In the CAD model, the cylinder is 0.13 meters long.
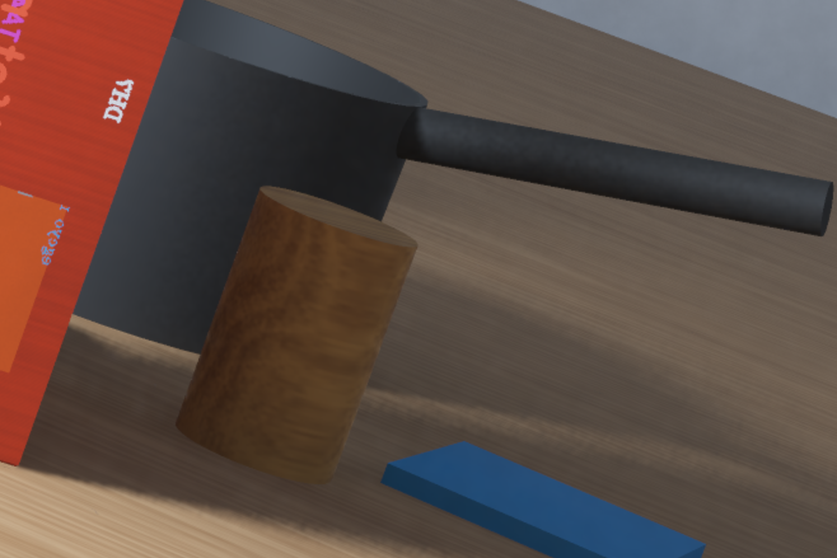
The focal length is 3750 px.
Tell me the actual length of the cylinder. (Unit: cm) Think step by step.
Real size = 13.0 cm (as stated)
So the length is 13.0 cm.
